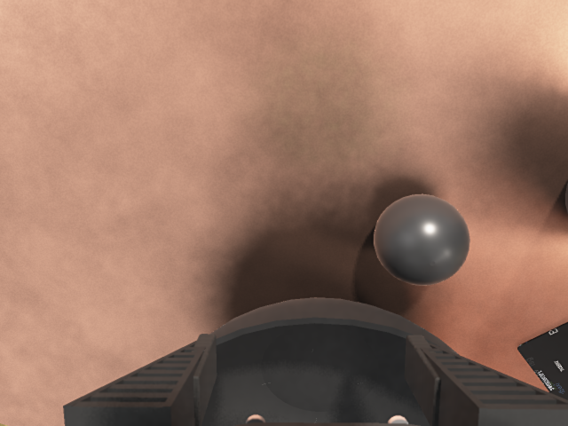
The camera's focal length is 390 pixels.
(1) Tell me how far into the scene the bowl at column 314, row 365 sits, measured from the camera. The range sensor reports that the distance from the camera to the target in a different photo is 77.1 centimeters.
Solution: Maybe 24.6 centimeters.
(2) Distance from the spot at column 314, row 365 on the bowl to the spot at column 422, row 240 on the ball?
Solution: Roughly 12.2 centimeters.
